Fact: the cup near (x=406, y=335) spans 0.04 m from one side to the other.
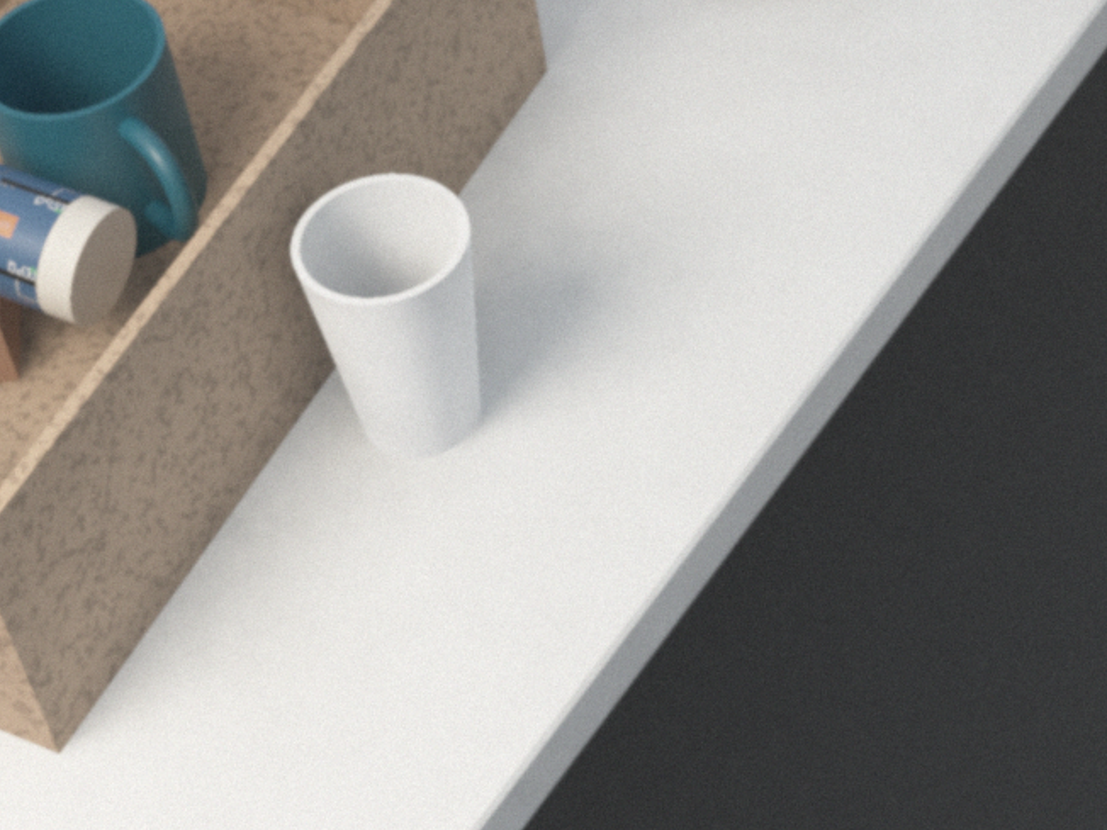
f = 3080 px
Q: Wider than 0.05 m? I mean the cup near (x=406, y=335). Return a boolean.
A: false
